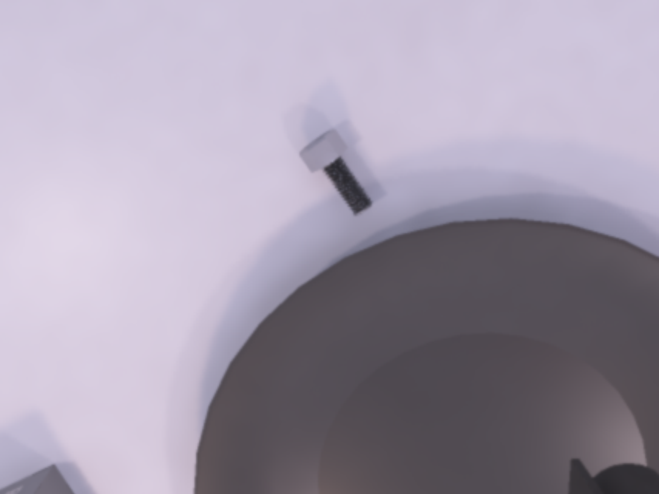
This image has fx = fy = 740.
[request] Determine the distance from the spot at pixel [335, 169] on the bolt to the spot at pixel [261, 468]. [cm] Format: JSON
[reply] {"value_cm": 13.9}
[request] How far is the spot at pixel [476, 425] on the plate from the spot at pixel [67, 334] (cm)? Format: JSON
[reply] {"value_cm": 18.8}
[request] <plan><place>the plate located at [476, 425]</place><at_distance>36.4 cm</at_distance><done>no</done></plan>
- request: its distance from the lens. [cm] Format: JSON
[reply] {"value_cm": 33.3}
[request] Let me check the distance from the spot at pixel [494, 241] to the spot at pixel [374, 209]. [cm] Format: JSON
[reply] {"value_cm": 5.1}
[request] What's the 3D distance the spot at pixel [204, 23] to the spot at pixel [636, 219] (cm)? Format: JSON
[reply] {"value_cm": 19.4}
